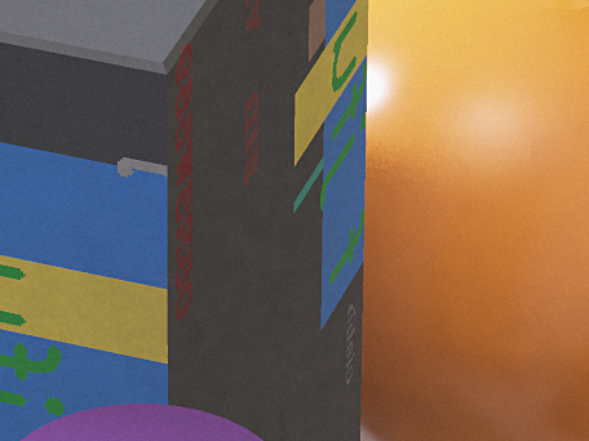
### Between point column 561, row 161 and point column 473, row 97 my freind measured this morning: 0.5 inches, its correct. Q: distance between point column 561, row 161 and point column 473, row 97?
0.5 inches, as you mentioned.

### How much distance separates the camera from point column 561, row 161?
27.4 inches.

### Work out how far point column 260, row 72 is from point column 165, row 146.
It comes to 1 inch.

